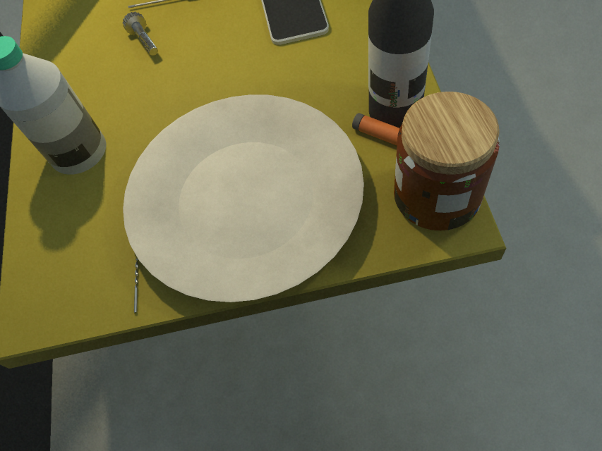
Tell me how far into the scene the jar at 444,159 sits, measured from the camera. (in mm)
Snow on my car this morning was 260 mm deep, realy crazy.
466 millimeters
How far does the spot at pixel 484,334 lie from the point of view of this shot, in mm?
1131 millimeters
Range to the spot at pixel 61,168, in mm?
637 millimeters
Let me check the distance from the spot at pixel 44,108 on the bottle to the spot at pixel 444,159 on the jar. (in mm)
386 millimeters
